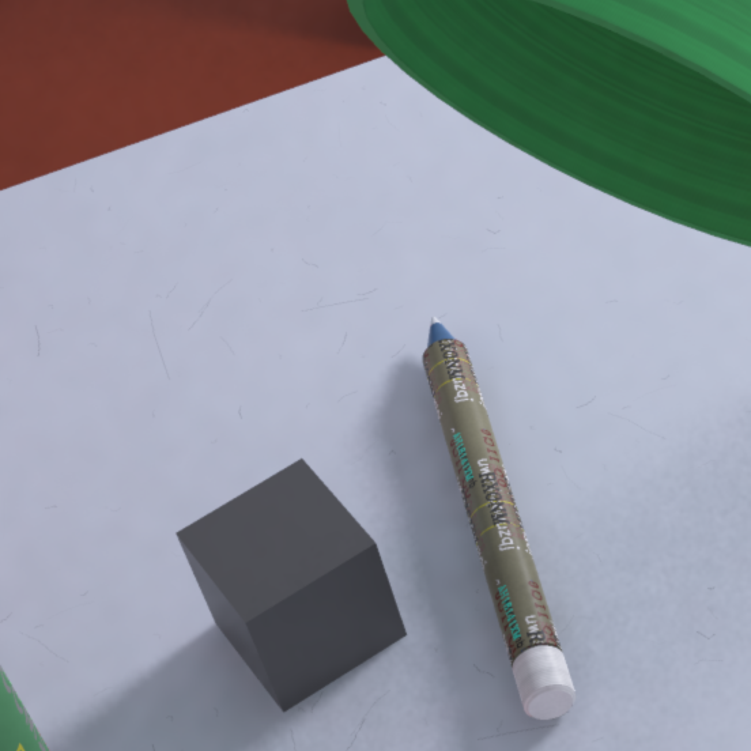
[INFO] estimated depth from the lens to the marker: 55.5 cm
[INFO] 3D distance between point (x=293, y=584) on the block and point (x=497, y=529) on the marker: 5.9 cm
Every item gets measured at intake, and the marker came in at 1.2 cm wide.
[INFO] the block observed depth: 50.4 cm
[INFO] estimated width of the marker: 1.2 cm
